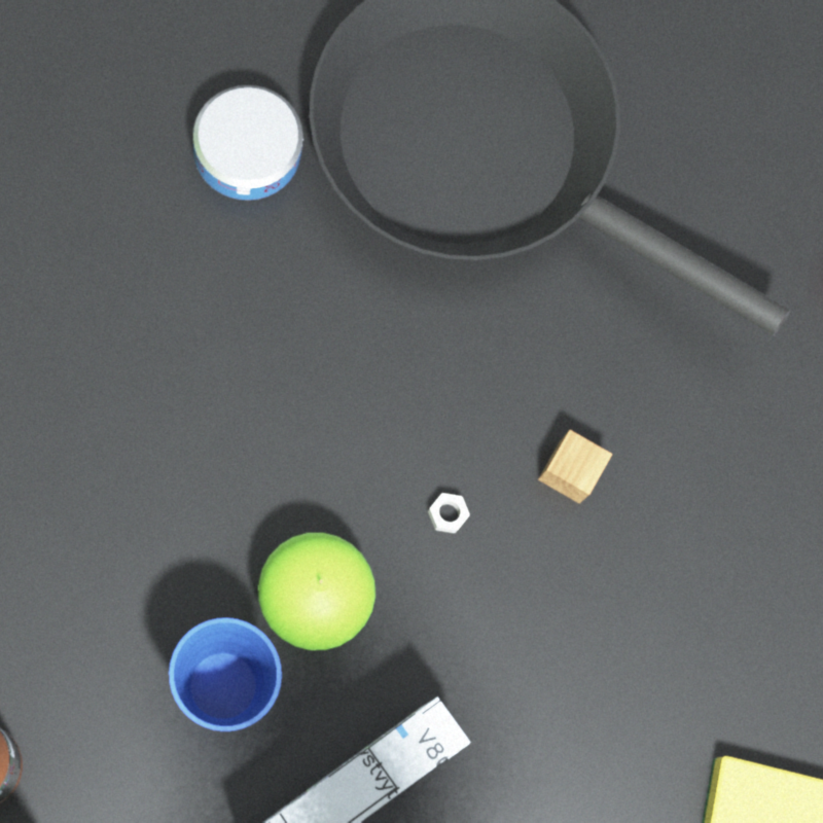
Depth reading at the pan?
Its depth is about 1.42 m.

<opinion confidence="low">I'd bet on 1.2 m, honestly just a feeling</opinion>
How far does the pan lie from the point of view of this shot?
1.42 m.

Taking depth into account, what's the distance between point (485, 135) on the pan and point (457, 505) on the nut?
Roughly 0.3 m.

